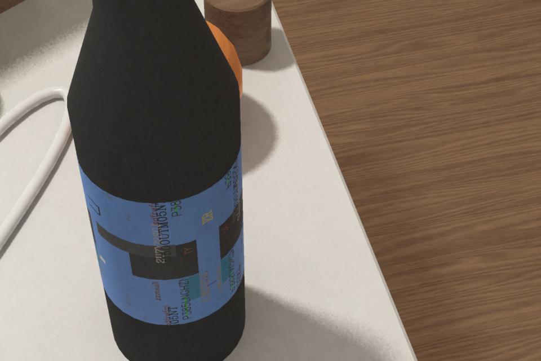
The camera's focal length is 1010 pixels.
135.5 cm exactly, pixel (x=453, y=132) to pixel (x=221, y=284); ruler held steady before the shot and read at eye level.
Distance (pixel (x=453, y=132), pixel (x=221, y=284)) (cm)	135.5
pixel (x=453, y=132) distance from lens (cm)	167.8
